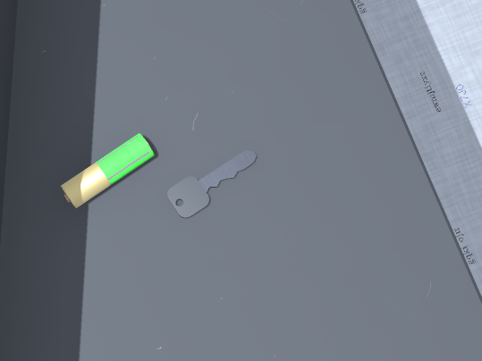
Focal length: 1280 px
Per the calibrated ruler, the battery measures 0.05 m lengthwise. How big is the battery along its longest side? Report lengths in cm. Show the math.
Real size ~ 5.0 cm, as given
Answer: 5.0 cm
